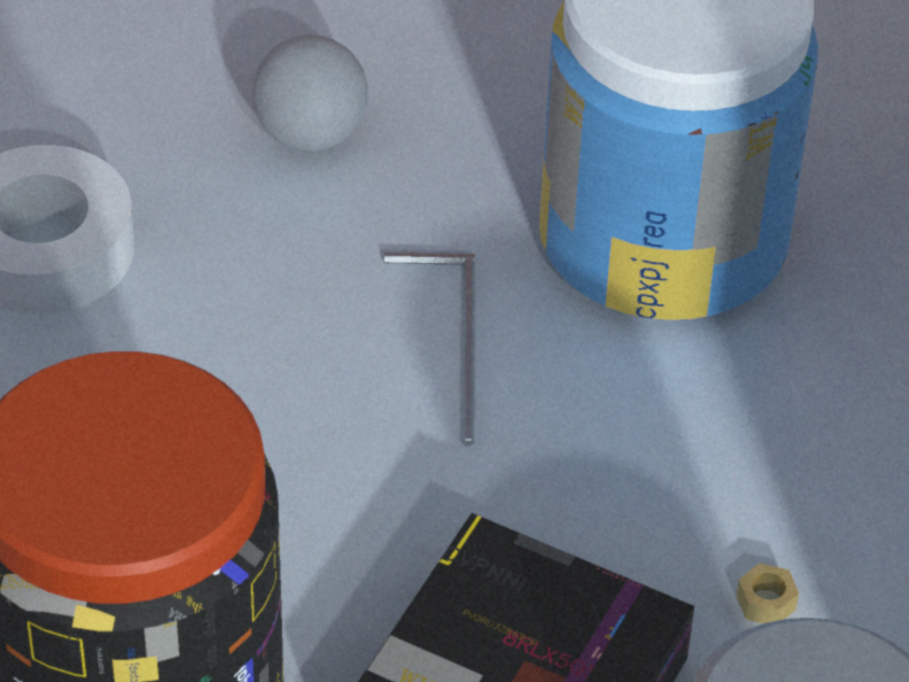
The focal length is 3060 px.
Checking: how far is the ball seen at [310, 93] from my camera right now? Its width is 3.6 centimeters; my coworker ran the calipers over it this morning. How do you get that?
Physical size ≈ 3.6 cm (given)
Opposite edges: (253, 93), (367, 93)
Size in pixels = 367 - 253 = 114 px
Distance from the camera = focal length * physical size / size in pixels = 3060 * 3.6 / 114 = 96.6 cm
